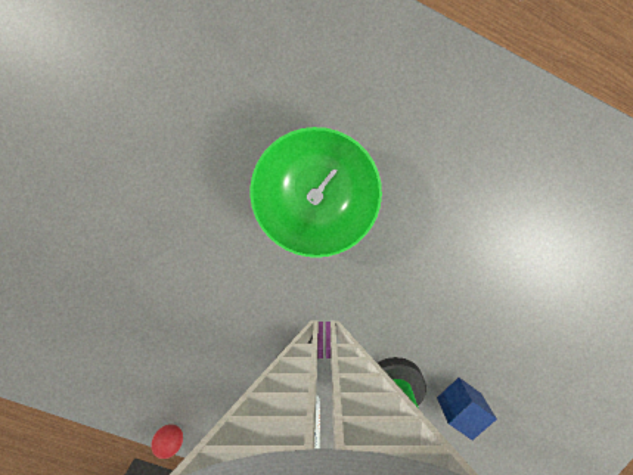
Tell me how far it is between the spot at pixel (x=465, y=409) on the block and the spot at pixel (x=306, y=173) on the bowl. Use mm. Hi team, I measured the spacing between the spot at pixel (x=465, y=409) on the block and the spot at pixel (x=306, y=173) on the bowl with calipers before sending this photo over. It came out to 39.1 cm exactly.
Based on your figure, 391 mm.
